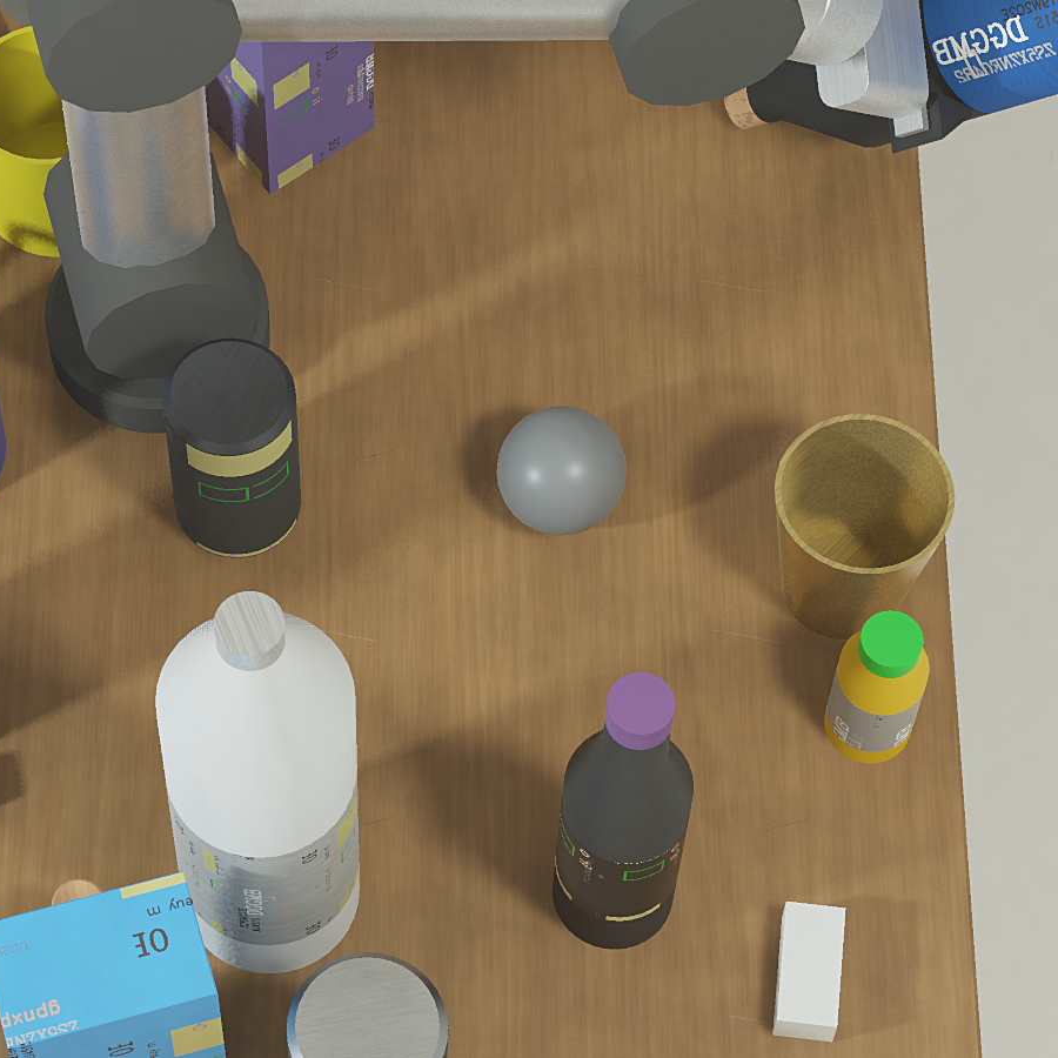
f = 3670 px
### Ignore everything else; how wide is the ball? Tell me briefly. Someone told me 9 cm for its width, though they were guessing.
Something like 7 cm.

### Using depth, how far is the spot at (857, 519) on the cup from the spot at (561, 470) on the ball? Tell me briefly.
About 16 cm.

